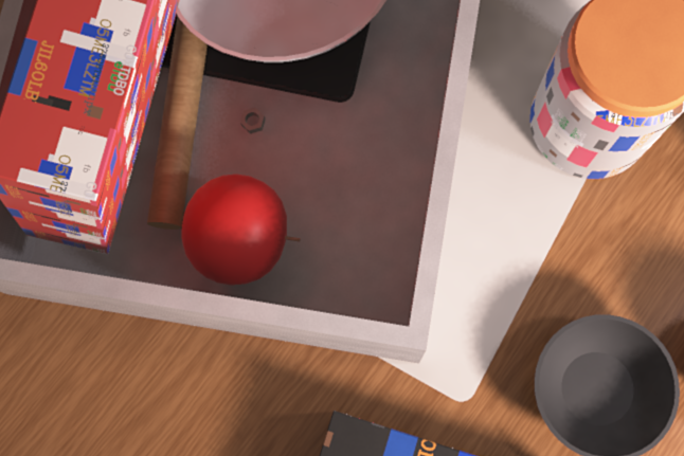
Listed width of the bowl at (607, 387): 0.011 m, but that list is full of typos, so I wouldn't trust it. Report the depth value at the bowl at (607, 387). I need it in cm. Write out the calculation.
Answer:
Actual size ≈ 9.6 cm
Endpoints: (554, 335), (659, 440)
Apparent size = sqrt((659 - 554)^2 + (440 - 335)^2) = 148 px
Focal length ≈ 950 px
Distance = focal length * actual size / apparent size = 950 * 9.6 / 148 = 61.6 cm
